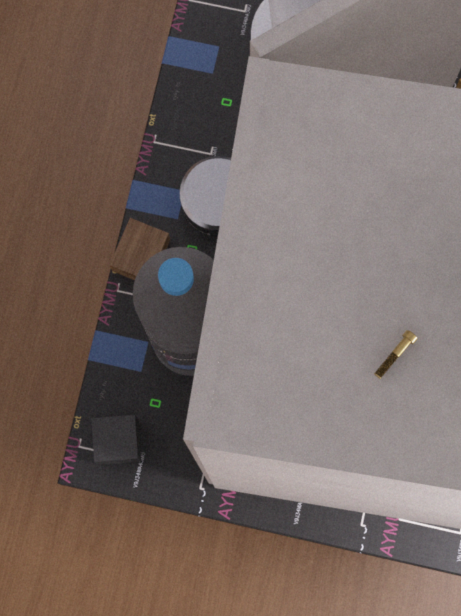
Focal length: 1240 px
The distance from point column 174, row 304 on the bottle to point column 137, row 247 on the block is 0.278 metres.
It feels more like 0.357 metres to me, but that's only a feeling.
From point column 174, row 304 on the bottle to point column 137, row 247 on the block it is 0.278 metres.
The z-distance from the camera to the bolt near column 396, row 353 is 0.805 metres.
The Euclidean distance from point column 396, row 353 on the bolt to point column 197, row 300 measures 0.325 metres.
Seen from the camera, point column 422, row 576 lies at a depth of 2.007 metres.
